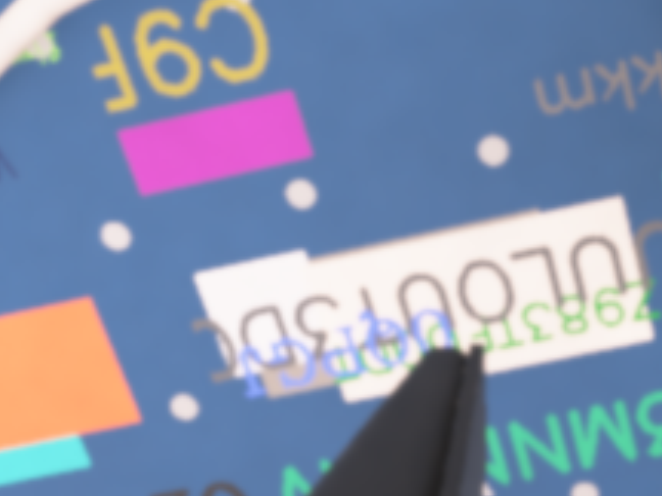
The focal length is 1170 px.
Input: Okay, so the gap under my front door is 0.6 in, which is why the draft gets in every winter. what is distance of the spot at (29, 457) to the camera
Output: 8.5 in
